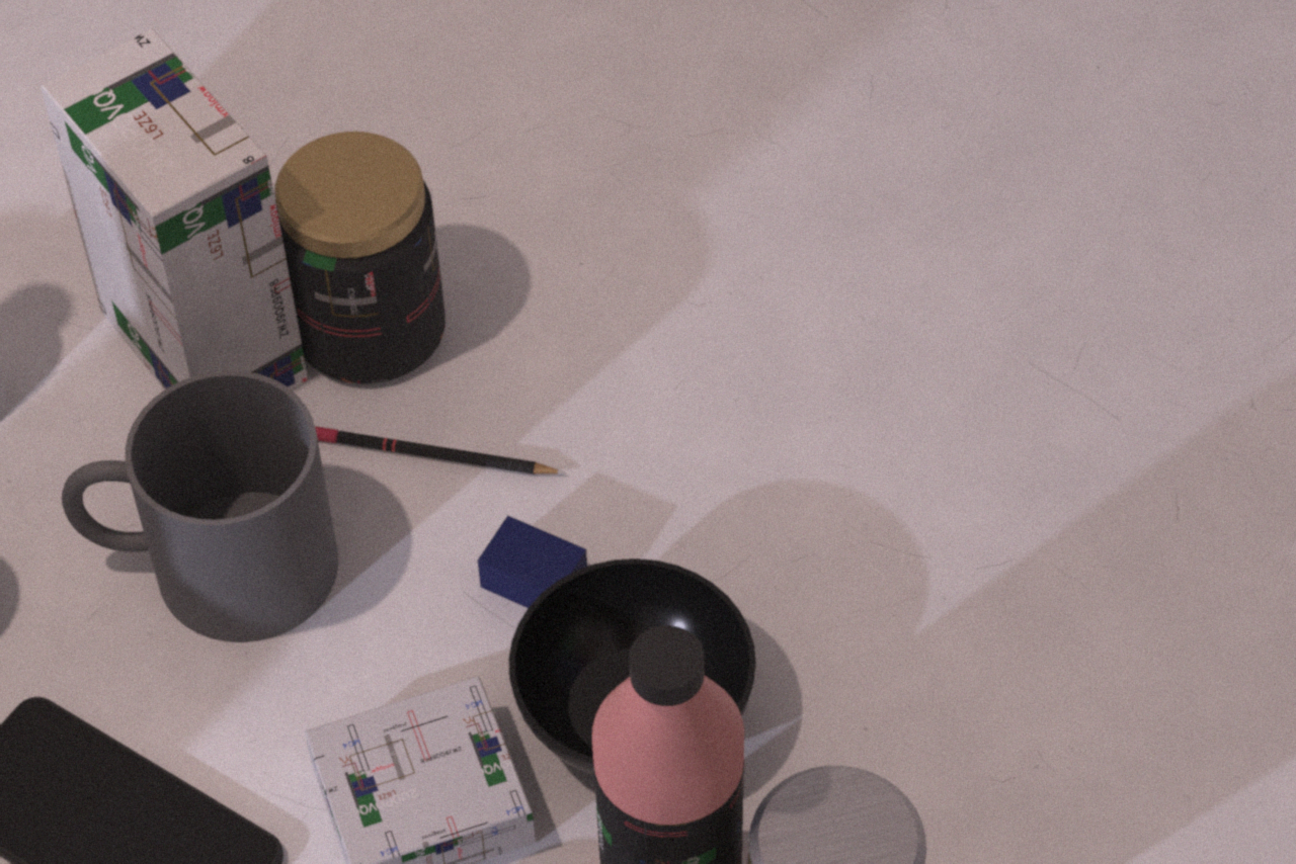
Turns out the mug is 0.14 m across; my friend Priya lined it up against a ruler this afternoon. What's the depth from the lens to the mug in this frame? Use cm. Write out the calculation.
True size = 14.0 cm (your figure)
Edges: (139, 416), (324, 601)
Size in pixels = √((324 - 139)² + (601 - 416)²) = 262 px
Focal length ≈ 2910 px
Distance = focal length · true size / size in pixels = 2910 · 14.0 / 262 = 155.5 cm
